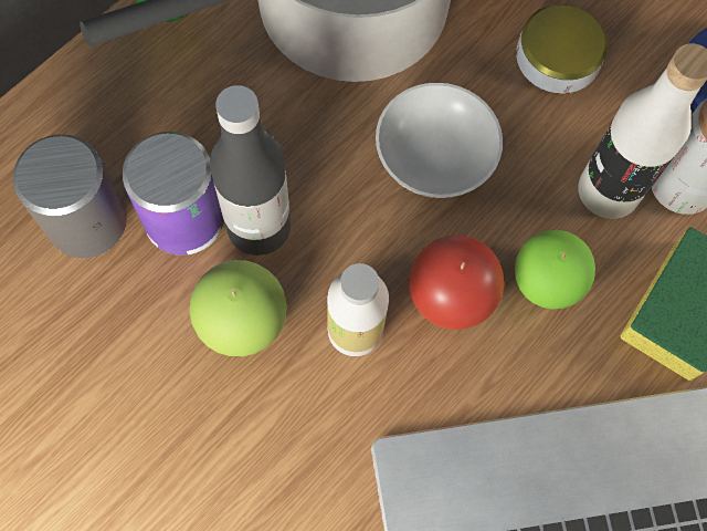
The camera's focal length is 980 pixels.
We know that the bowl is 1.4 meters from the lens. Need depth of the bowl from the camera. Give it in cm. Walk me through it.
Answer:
Distance ≈ 140.0 cm (as stated)
So the depth is 140.0 cm.
